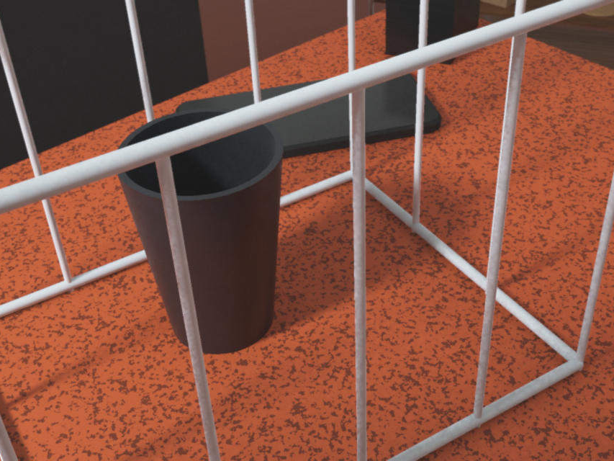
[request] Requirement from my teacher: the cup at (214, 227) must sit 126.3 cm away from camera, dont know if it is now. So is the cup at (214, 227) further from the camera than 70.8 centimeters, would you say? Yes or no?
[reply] no
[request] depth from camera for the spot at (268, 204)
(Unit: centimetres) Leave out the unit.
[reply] 34.8
